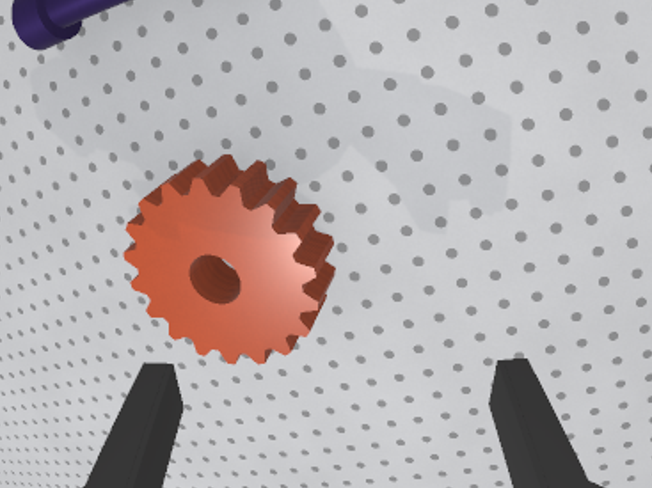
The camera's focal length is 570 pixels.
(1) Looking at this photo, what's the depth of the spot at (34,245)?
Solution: About 18.9 cm.
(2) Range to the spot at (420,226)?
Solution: About 14.6 cm.
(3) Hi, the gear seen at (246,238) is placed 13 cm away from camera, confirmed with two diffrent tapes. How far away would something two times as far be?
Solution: 26 cm.
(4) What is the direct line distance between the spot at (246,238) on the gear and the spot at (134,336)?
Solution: About 7.4 cm.
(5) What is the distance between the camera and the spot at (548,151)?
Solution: About 11.8 cm.
